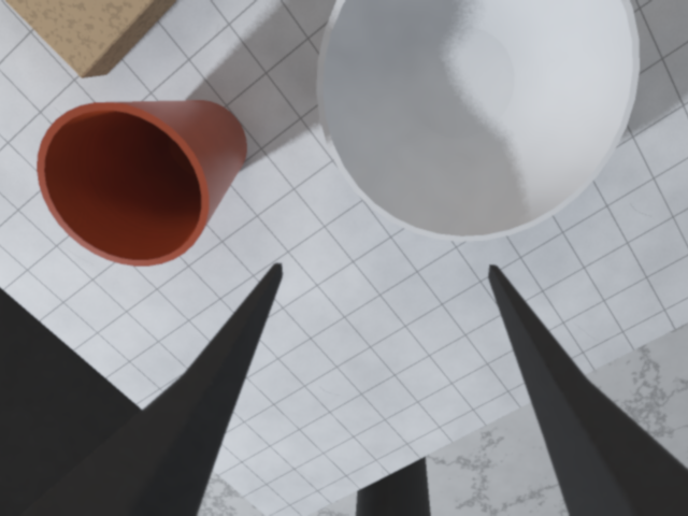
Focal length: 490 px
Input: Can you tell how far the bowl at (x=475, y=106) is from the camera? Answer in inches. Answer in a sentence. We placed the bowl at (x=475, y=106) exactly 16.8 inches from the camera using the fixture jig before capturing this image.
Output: It's 16.8 inches away.
